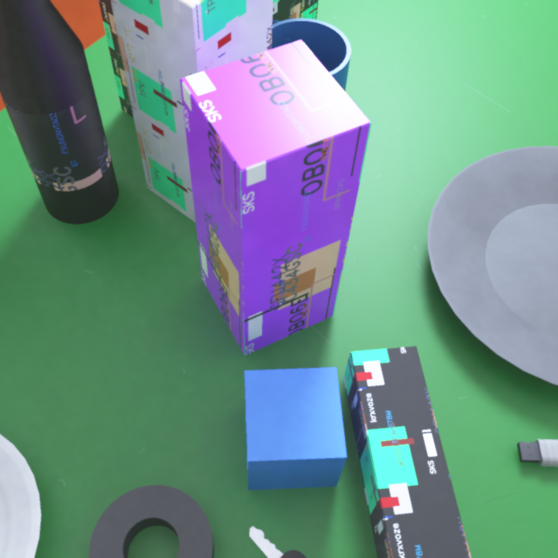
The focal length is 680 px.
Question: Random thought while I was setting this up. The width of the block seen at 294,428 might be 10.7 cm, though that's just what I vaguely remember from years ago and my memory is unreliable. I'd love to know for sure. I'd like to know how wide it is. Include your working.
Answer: Depth ≈ 38.8 cm
Endpoints: (246, 430), (342, 426)
Size in pixels = √((342 − 246)² + (430 − 426)²) = 96 px
Real size = depth × size in pixels ÷ focal length = 38.8 × 96 ÷ 680 = 5.5 cm
